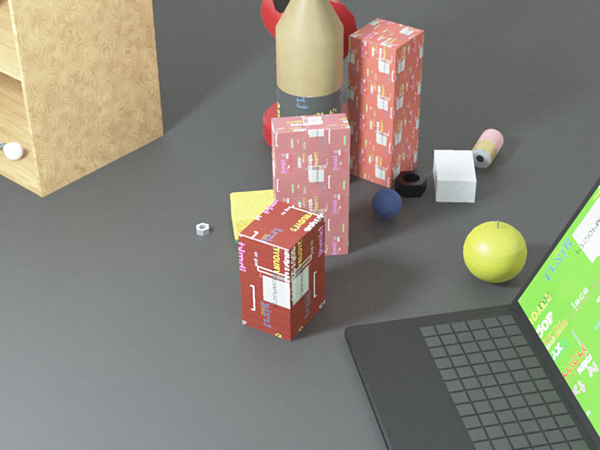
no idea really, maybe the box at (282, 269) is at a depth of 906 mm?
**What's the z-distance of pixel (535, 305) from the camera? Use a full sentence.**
The z-distance from the camera to pixel (535, 305) is 1310 mm.

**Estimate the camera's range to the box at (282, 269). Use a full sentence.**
The camera sees the box at (282, 269) at a depth of 1264 mm.

